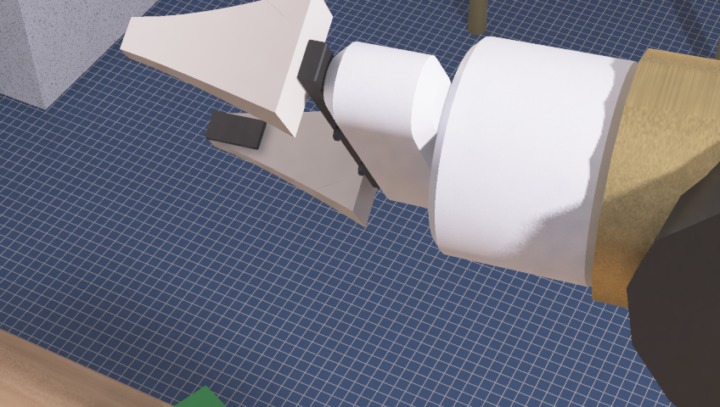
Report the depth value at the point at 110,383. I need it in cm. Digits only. 76.3
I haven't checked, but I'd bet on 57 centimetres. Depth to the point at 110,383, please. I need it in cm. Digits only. 76.3
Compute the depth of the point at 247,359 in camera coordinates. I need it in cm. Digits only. 160.6
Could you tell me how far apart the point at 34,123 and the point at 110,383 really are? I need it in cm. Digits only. 122.1
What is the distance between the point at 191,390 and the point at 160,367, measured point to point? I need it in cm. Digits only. 5.4
